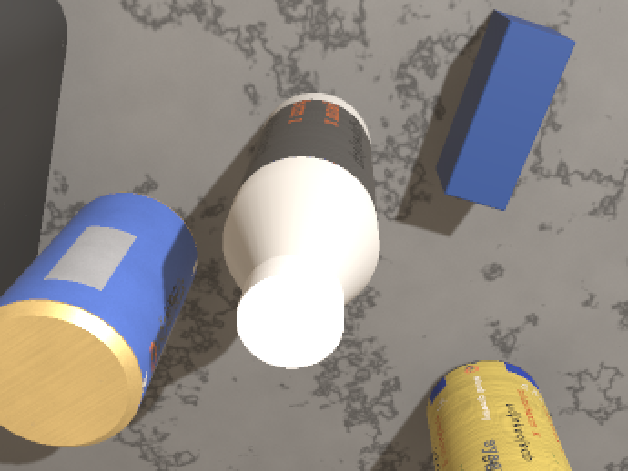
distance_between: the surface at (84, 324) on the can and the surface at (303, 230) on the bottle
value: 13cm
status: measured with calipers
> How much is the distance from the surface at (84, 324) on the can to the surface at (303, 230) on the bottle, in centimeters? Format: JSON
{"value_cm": 13}
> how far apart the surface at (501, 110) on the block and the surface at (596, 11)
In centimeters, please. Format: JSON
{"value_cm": 9.5}
